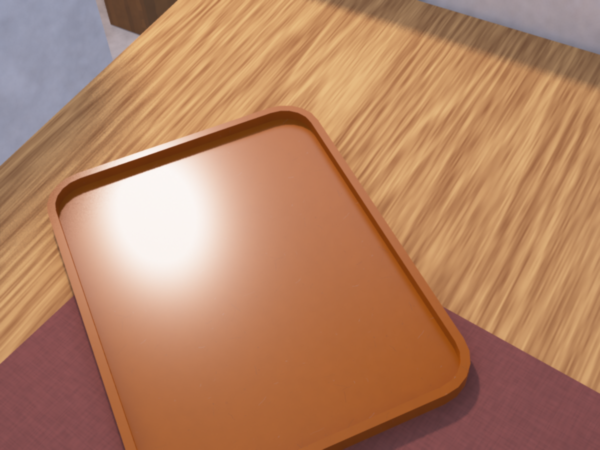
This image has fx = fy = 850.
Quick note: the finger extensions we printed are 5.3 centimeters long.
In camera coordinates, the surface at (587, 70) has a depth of 67.7 centimeters.
